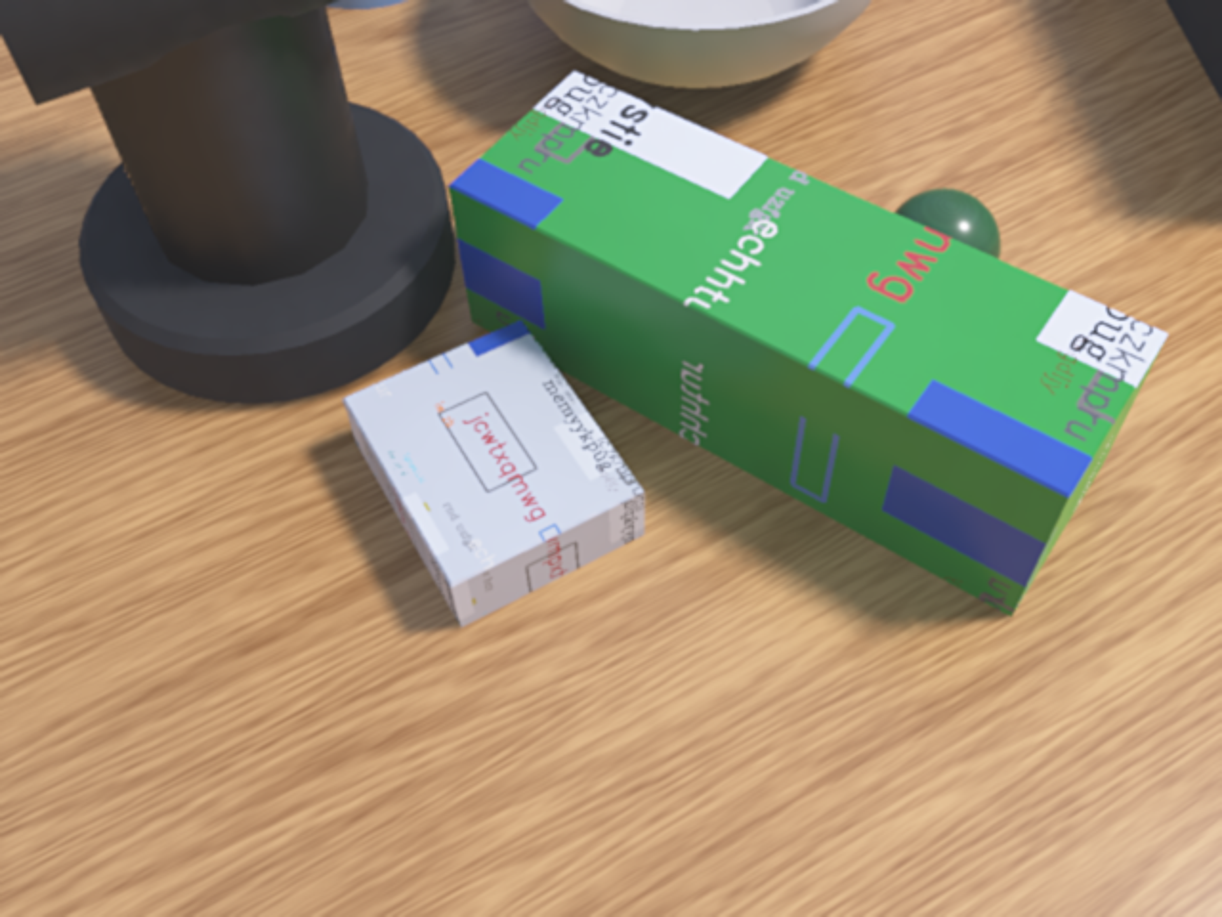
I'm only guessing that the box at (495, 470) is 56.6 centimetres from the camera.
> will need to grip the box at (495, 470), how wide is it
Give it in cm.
7 centimetres
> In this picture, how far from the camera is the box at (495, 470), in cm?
41 centimetres
